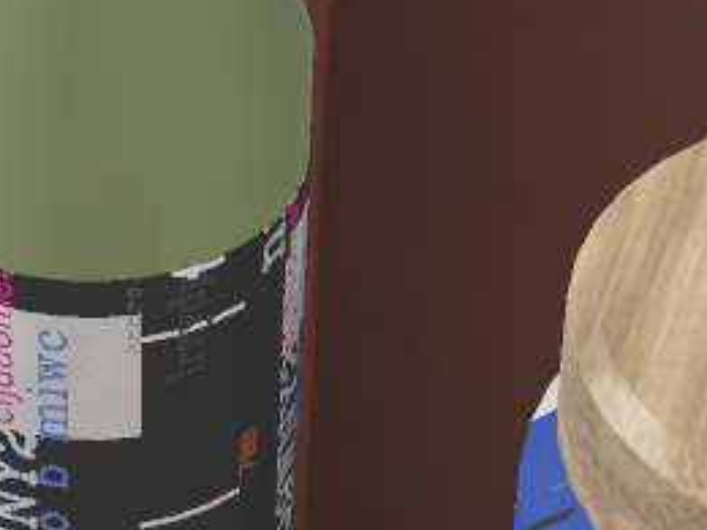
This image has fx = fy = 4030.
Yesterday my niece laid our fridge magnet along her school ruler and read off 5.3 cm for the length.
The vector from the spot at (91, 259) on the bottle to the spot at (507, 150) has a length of 4.7 cm.
